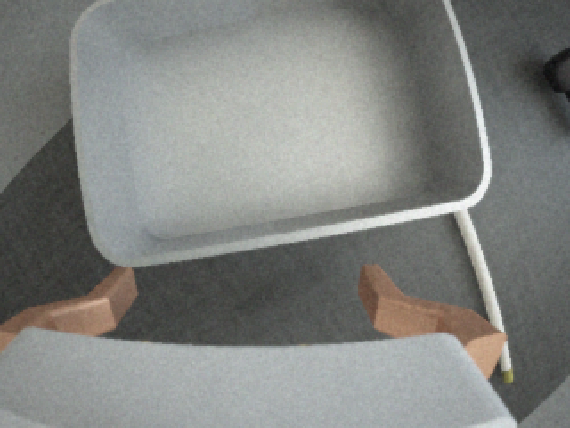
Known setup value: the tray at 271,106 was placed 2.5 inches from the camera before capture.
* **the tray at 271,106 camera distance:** 2.5 inches
